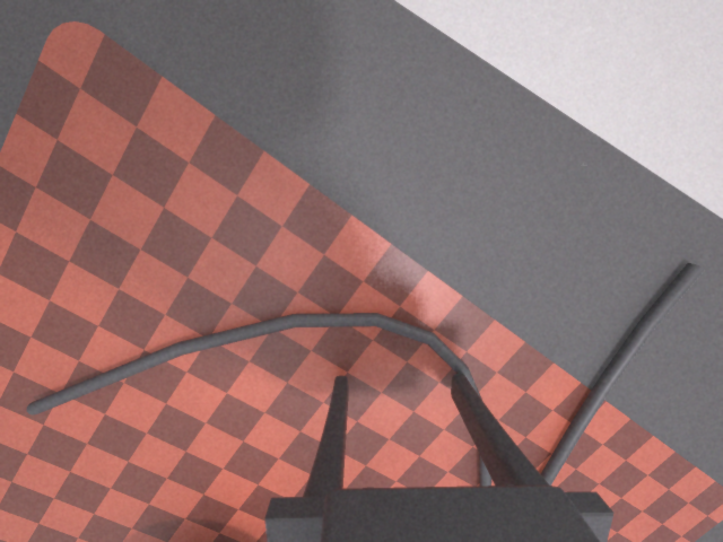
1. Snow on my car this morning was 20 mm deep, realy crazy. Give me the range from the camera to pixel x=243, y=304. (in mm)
125 mm
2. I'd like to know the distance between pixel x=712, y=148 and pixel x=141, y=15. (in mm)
1765 mm
